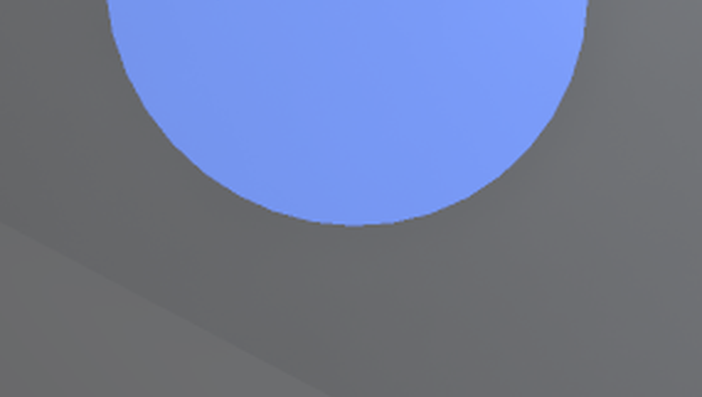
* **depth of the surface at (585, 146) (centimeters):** 22.1
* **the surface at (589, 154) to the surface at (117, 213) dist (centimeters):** 10.2
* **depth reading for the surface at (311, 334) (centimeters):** 24.2
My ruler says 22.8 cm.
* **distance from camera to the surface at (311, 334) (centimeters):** 22.8
